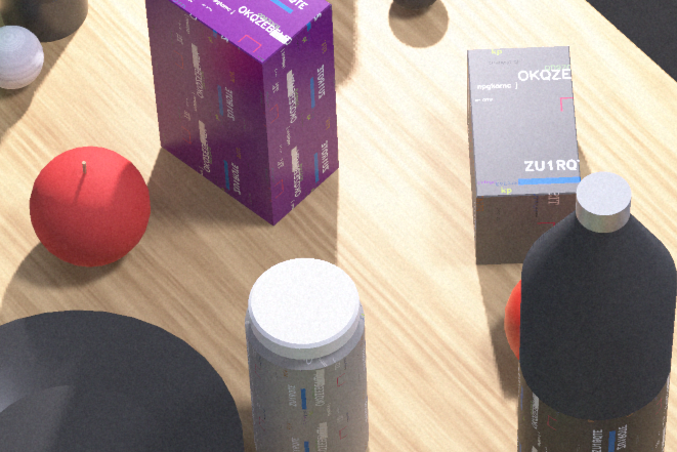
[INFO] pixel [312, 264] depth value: 2.11 m
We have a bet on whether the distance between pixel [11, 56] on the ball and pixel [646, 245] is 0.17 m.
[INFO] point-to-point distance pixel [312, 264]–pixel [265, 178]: 0.18 m
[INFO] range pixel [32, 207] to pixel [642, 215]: 0.4 m
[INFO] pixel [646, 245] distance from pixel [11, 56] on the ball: 0.57 m
